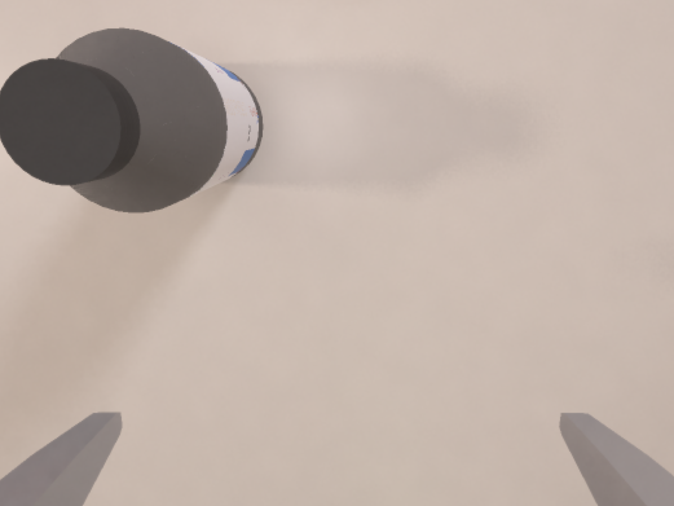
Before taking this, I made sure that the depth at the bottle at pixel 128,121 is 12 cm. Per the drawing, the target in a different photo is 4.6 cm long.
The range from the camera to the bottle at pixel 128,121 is 12 cm.
